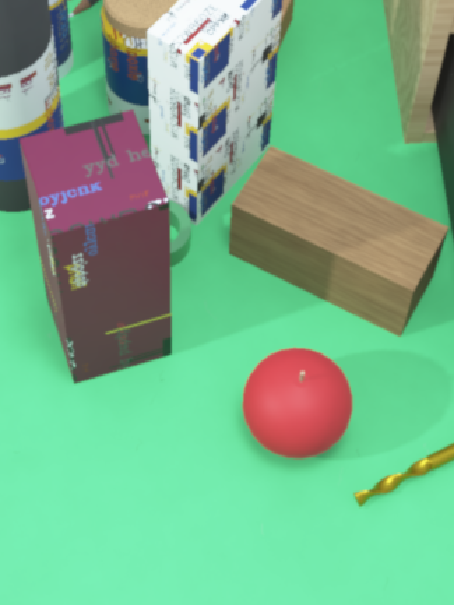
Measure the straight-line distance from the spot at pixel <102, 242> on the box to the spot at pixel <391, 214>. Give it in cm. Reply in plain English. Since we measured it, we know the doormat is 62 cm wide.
Taking depth into account, the spot at pixel <102, 242> on the box and the spot at pixel <391, 214> are 22 cm apart.
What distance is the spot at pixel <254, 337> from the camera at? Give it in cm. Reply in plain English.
The camera sees the spot at pixel <254, 337> at a depth of 89 cm.
